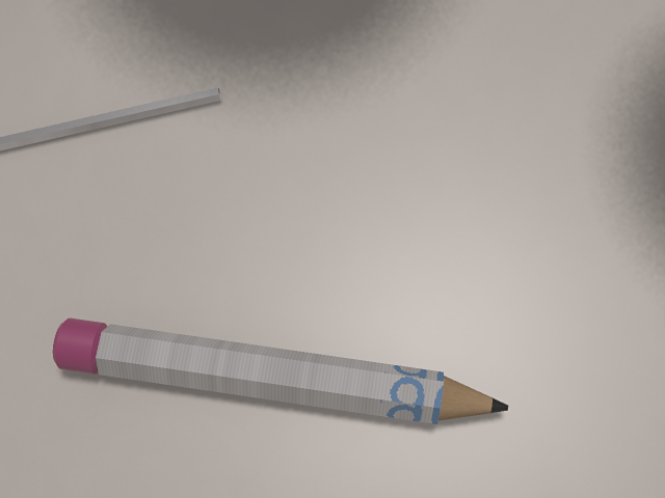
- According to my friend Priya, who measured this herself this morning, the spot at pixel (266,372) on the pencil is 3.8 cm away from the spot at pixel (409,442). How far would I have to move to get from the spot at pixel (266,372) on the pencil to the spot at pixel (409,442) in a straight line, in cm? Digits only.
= 3.8
